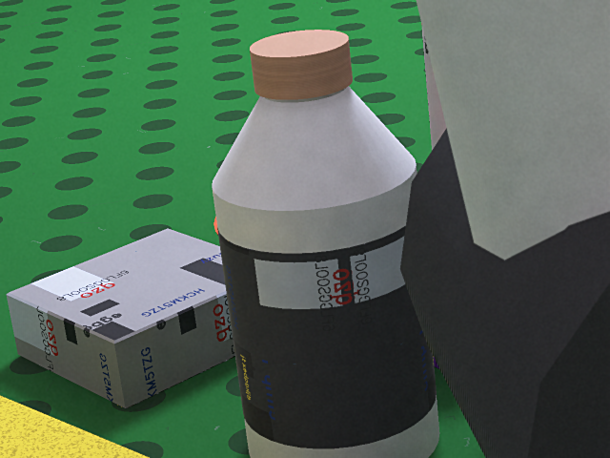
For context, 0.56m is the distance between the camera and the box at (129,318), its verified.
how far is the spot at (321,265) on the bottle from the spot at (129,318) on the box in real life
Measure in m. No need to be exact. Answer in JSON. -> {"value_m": 0.12}
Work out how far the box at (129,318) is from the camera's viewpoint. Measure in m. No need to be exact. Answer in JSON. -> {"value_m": 0.56}
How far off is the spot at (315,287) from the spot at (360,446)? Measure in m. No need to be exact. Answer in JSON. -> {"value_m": 0.06}
